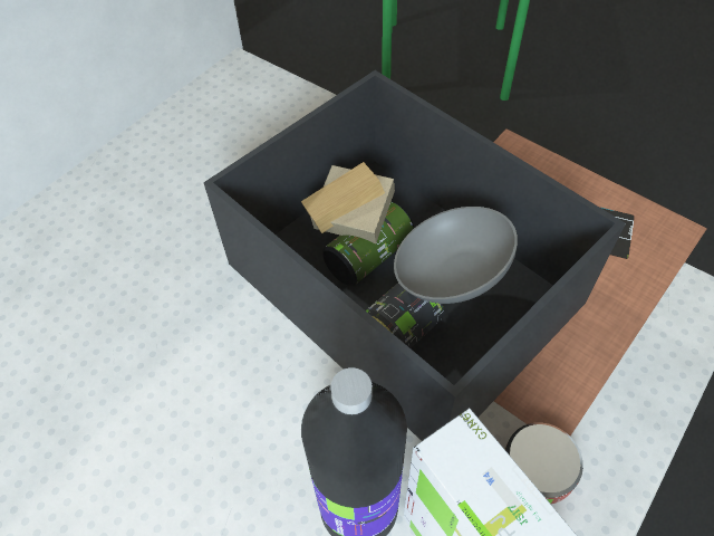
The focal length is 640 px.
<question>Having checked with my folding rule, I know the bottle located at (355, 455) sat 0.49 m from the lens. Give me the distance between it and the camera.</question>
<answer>0.49 m</answer>
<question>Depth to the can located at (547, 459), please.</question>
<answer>around 0.706 m</answer>
